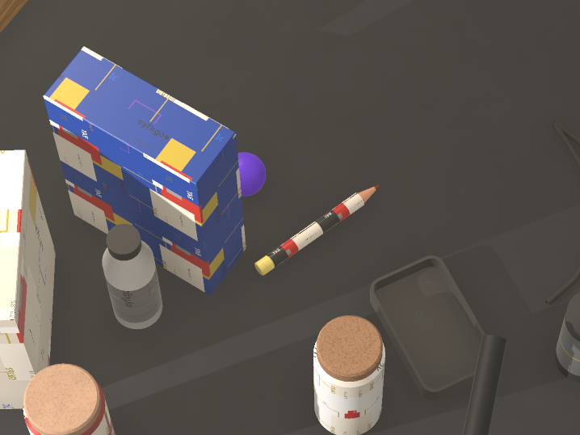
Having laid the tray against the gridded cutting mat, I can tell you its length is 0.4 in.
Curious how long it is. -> It looks closer to 0.4 ft, so I'd double-check that 0.4 in.
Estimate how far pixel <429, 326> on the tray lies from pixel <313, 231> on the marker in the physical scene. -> About 0.5 ft.
